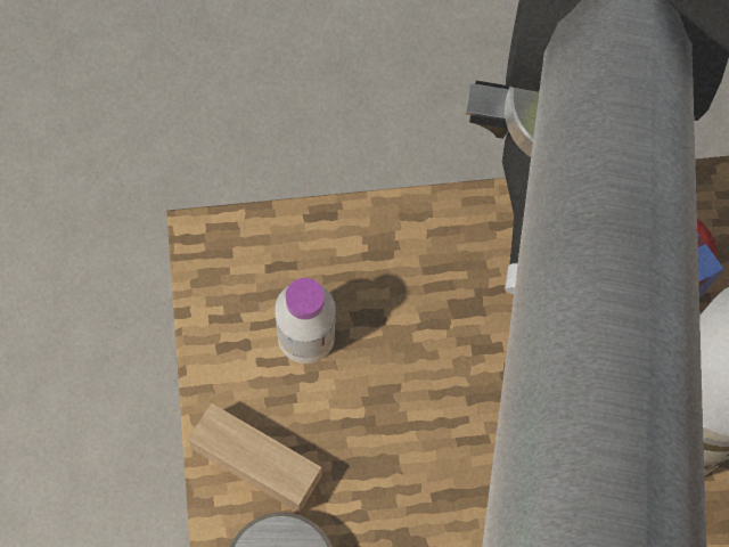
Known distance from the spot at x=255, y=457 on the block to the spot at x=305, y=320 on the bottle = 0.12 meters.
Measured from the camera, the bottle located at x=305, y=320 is 1 meter away.
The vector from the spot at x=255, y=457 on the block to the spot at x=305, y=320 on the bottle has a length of 0.12 meters.
